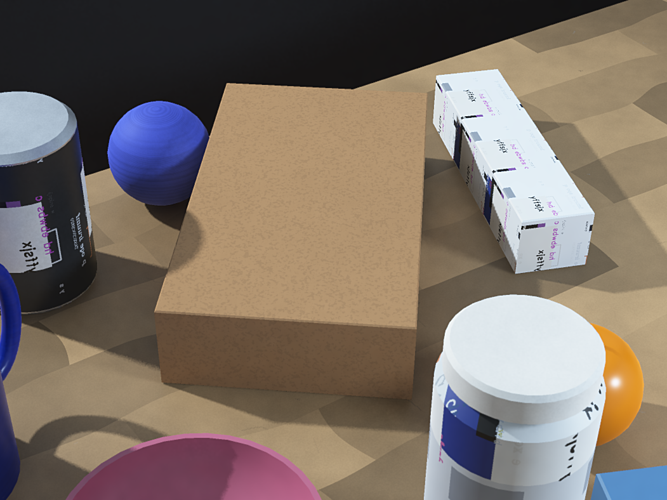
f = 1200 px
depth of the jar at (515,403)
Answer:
43.7cm
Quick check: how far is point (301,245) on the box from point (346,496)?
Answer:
14.6cm
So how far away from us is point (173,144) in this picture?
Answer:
73.6cm
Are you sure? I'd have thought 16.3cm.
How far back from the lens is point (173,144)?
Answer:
73.6cm
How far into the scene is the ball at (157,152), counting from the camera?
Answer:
73.4cm
